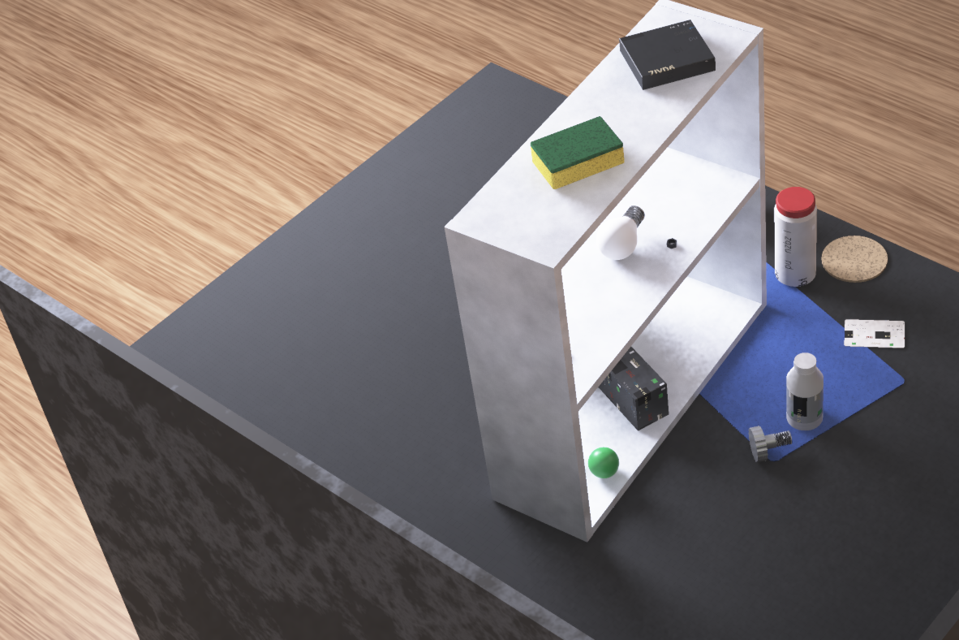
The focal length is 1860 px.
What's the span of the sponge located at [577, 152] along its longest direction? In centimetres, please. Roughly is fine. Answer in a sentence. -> My estimate is 10 cm.
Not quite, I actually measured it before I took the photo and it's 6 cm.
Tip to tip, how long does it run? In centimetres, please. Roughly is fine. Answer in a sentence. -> The answer is 6 cm.
